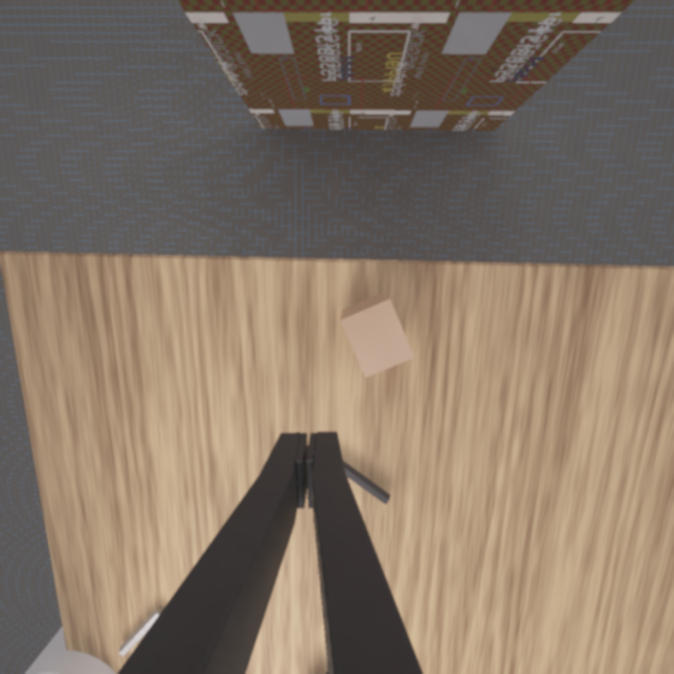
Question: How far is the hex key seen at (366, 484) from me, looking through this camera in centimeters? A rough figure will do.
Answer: 25

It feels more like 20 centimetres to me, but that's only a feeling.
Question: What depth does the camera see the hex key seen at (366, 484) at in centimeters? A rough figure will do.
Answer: 25

